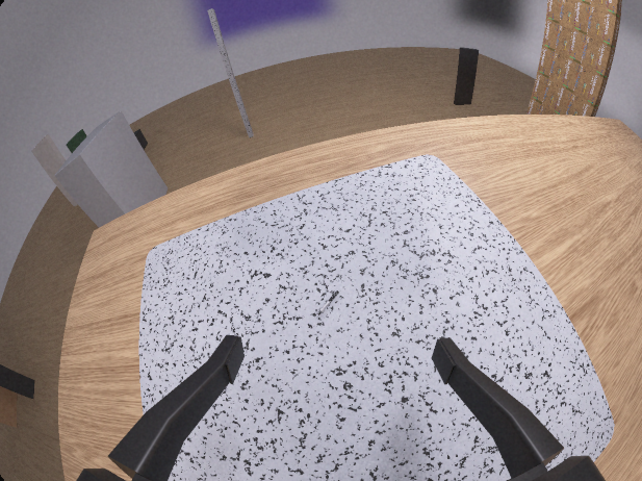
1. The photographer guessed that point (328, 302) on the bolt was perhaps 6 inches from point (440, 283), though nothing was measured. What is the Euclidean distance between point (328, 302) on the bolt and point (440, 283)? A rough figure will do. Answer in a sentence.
From point (328, 302) on the bolt to point (440, 283) it is 4 inches.
